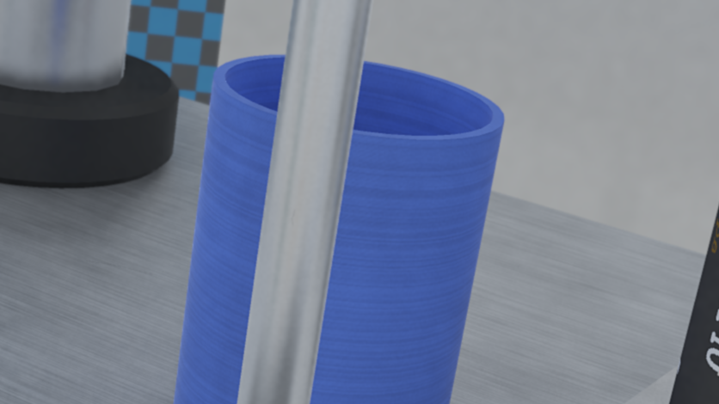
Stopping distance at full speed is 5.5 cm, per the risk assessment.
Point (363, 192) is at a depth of 34.9 cm.
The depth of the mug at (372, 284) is 35.8 cm.
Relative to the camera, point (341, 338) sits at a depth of 36.2 cm.
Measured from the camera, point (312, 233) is 24.7 cm away.
